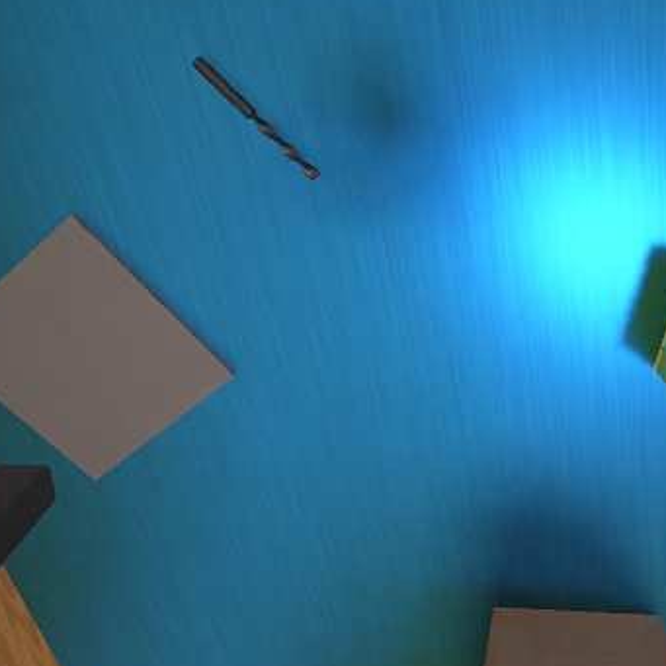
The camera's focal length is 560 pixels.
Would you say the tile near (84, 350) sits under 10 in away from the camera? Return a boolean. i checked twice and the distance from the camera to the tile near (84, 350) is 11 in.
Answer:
False.
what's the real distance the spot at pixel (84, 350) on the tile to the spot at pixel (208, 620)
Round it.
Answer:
7 in.
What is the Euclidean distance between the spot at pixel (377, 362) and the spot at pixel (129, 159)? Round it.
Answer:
5 in.
